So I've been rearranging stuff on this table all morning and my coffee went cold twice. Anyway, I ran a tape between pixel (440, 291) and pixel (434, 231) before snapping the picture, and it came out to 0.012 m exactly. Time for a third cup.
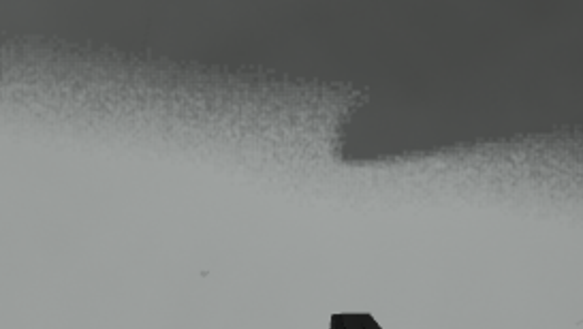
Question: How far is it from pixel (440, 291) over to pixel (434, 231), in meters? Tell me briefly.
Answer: Between pixel (440, 291) and pixel (434, 231), the distance is 0.012 m.

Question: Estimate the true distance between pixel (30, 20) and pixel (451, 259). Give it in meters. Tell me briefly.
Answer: The segment joining pixel (30, 20) and pixel (451, 259) has a length of 0.078 m.

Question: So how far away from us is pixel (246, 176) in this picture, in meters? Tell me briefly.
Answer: Relative to the camera, pixel (246, 176) sits at a depth of 0.125 m.

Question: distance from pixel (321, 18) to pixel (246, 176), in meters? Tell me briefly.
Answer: The segment joining pixel (321, 18) and pixel (246, 176) has a length of 0.029 m.

